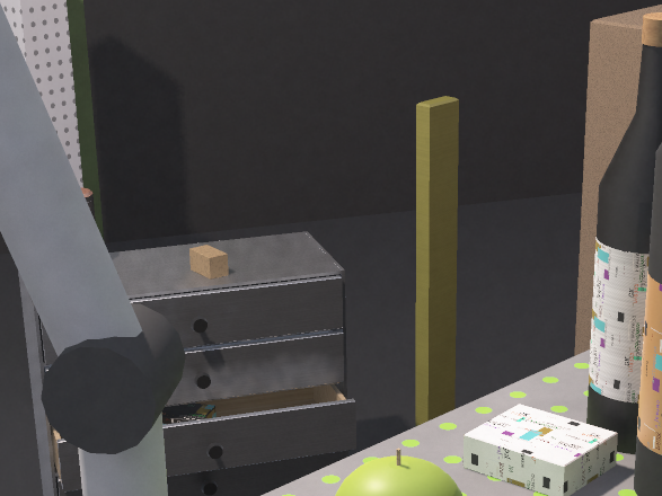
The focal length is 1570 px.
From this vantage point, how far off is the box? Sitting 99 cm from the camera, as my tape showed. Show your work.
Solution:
Depth = 99.0 cm (as stated)
No estimate is needed, so the answer is 99.0 cm.
